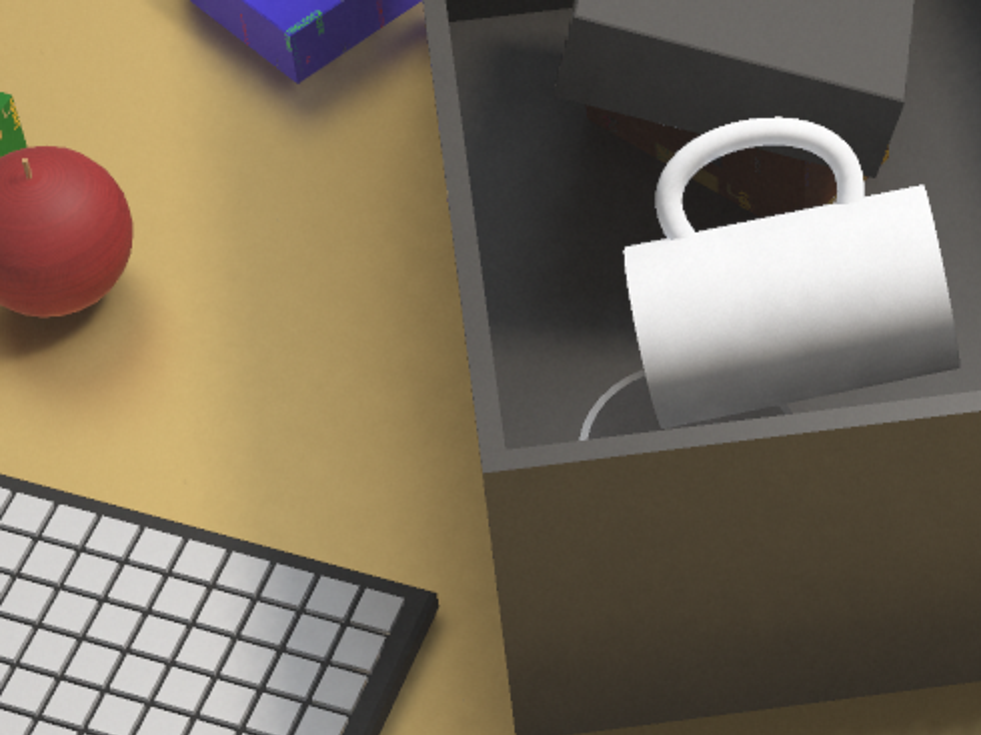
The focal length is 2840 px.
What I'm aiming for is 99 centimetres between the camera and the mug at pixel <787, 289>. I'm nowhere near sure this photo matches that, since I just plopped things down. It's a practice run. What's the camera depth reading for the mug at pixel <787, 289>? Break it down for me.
Physical span ~ 11.1 cm
Edge pixels: (629, 289), (933, 227)
Span in the image = sqrt((933 - 629)**2 + (289 - 227)**2) = 310 px
Distance from the camera = focal length * physical span / span in the image = 2840 * 11.1 / 310 = 101.7 cm
